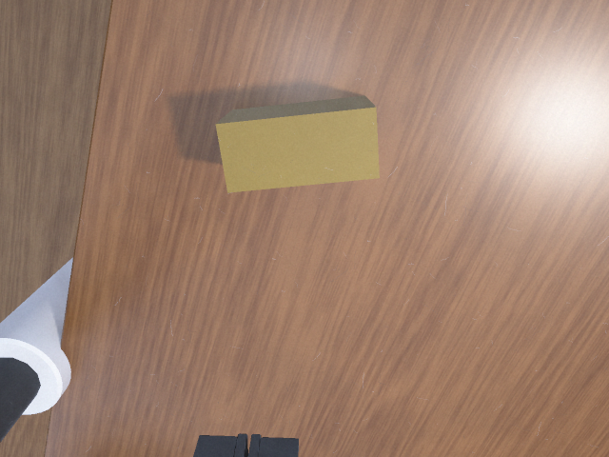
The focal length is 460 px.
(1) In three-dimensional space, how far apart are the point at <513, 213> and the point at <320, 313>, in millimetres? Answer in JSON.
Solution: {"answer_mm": 187}
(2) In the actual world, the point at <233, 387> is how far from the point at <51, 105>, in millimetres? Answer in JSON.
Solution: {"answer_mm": 884}
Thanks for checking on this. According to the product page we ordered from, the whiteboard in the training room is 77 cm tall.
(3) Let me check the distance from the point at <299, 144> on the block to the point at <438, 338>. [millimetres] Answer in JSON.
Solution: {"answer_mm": 242}
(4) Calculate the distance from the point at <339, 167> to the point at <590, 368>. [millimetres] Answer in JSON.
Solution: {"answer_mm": 334}
